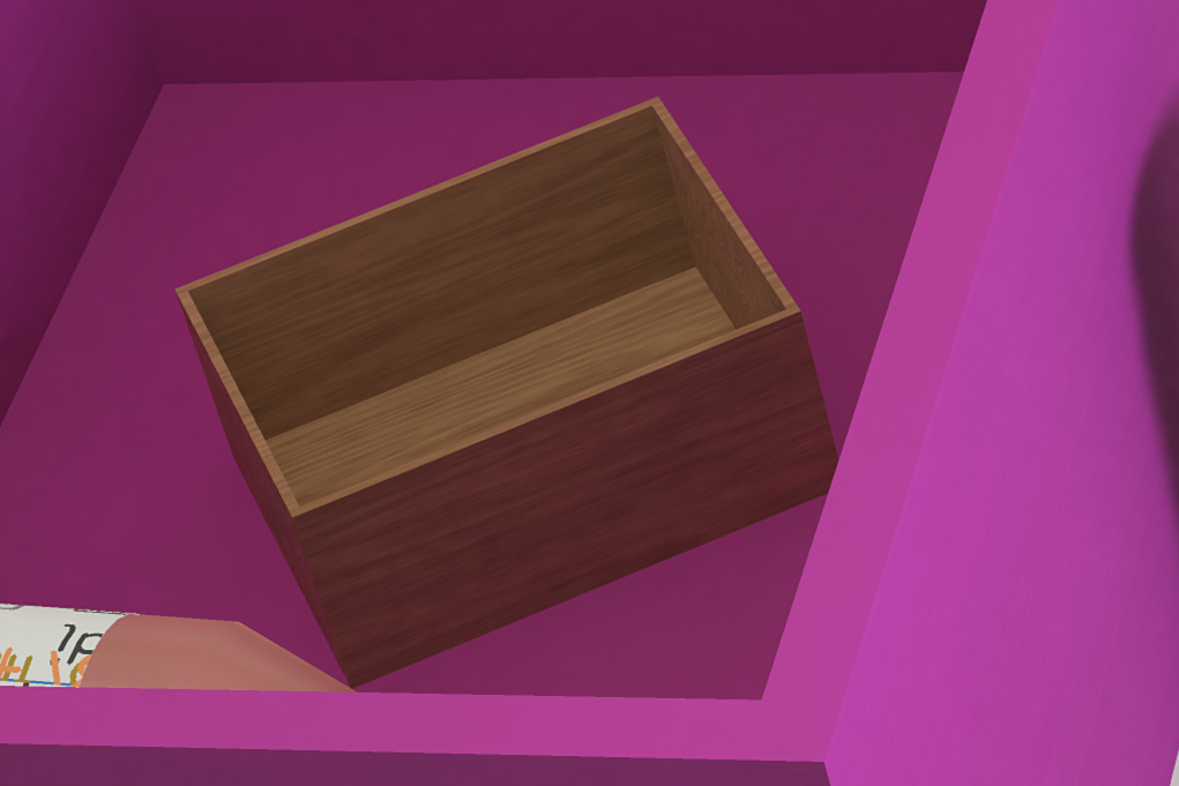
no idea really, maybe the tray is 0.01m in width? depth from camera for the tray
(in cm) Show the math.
Physical size ≈ 12.4 cm
Endpoints: (252, 493), (777, 277)
Size in the image = √((777 − 252)² + (493 − 277)²) = 568 px
Focal length ≈ 5740 px
Depth = focal length × physical size / size in the image = 5740 × 12.4 / 568 = 125.3 cm
